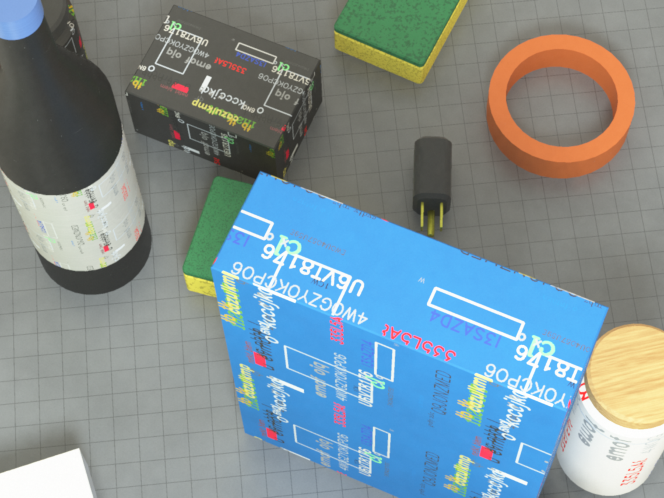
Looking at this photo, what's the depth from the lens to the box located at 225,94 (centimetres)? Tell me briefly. Estimated at 109.3 centimetres.
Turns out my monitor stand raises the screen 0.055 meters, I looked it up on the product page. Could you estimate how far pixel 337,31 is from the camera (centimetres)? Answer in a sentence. Its depth is about 114.7 centimetres.
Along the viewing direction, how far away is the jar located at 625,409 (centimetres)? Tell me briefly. 90.9 centimetres from the camera.
